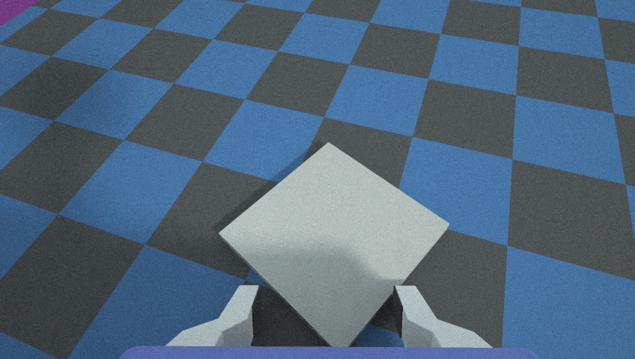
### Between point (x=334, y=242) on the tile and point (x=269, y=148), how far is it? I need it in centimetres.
7.1

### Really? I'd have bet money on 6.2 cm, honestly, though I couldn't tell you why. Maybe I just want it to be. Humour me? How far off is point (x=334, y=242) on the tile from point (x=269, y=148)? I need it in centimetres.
7.1

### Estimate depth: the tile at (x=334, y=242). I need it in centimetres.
16

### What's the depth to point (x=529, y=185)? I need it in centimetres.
18.1

